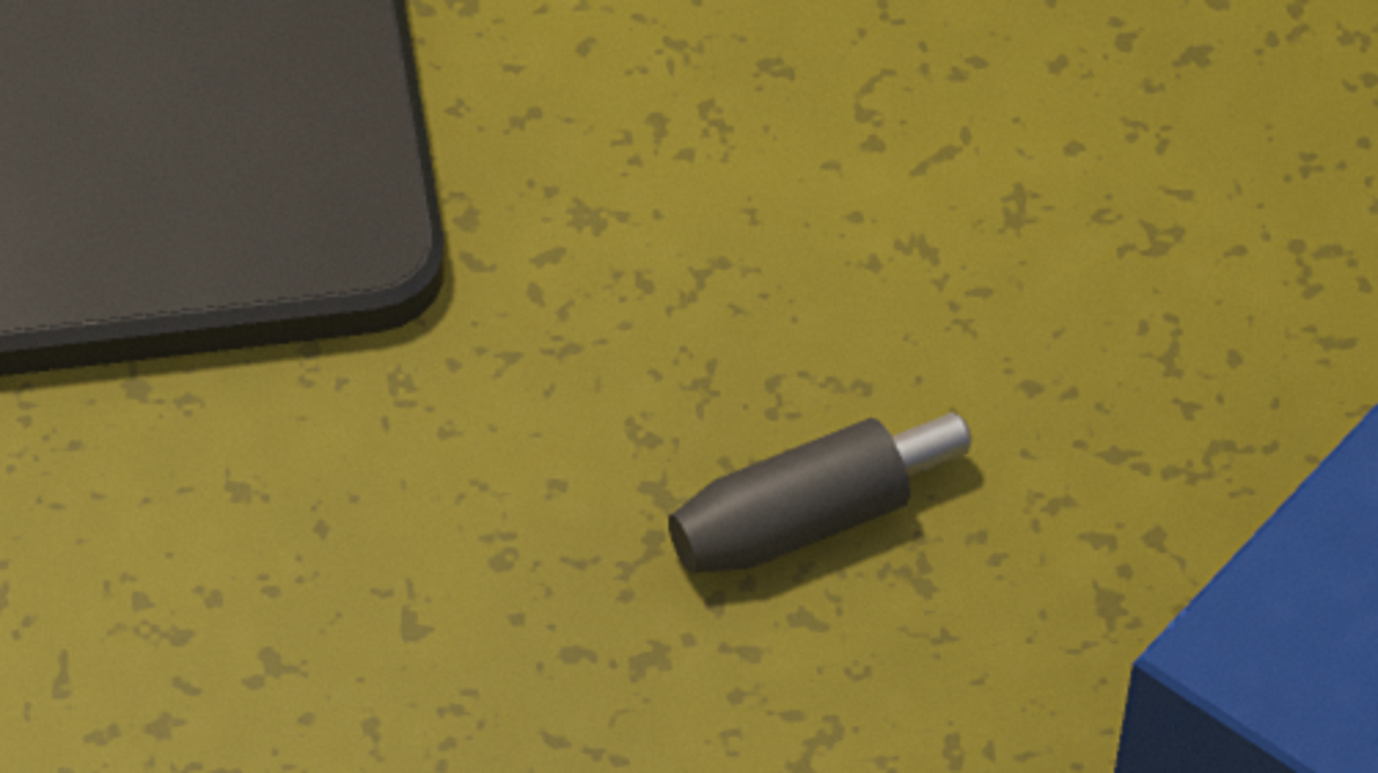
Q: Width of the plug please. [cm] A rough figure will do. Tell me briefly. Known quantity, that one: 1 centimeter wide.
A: It's 1 centimeter.
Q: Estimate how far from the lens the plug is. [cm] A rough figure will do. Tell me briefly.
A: Depth: 52 centimeters.
